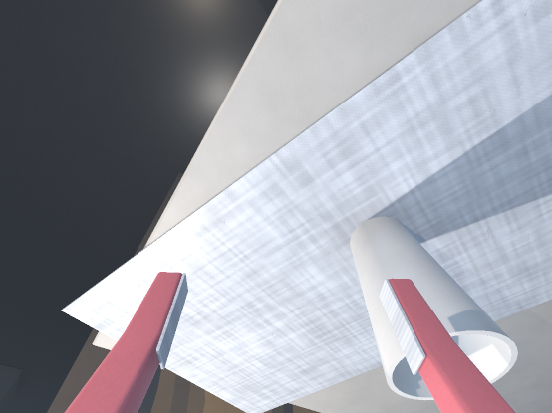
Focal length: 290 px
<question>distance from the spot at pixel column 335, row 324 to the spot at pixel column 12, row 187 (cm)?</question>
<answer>141.2 cm</answer>
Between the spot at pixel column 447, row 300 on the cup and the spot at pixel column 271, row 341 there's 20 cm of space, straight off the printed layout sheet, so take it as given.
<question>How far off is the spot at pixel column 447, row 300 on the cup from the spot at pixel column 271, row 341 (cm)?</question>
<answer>20 cm</answer>
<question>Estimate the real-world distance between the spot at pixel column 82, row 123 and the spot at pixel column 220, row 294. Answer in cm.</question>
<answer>96.4 cm</answer>
